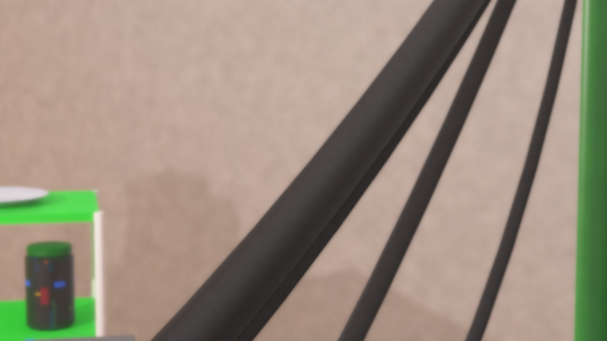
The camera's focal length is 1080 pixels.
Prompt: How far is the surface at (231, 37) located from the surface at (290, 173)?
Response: 50 cm

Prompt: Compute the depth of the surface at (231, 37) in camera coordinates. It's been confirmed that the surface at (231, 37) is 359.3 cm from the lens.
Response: 359.3 cm

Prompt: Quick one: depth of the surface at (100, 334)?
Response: 187.3 cm

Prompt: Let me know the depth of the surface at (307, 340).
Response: 354.3 cm

